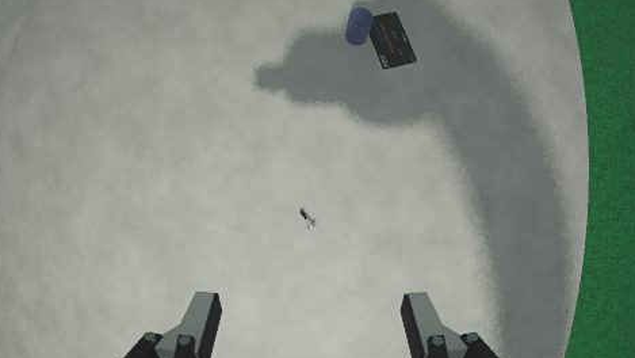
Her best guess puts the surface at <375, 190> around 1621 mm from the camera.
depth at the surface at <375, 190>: 445 mm
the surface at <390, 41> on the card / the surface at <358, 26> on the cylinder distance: 77 mm
